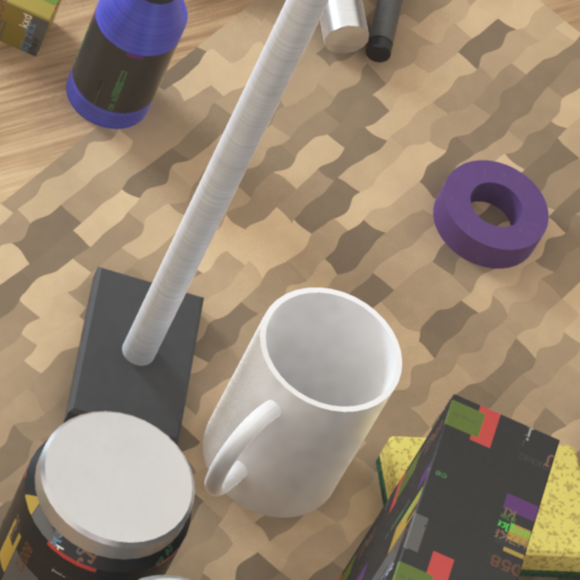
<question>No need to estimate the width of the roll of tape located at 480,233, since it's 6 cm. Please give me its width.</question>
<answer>6 cm</answer>
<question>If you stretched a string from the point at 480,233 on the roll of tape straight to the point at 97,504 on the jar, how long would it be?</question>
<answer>approximately 36 cm</answer>
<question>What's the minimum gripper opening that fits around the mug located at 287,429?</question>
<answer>approximately 7 cm</answer>
